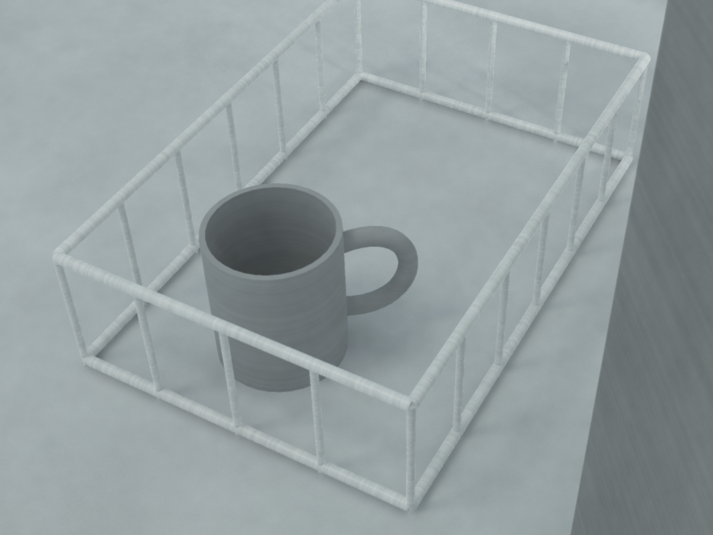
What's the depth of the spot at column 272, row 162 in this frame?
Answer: 26.8 in
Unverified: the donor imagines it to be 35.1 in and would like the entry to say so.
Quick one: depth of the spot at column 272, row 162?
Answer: 26.8 in
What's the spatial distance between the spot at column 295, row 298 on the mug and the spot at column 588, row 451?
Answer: 6.4 in
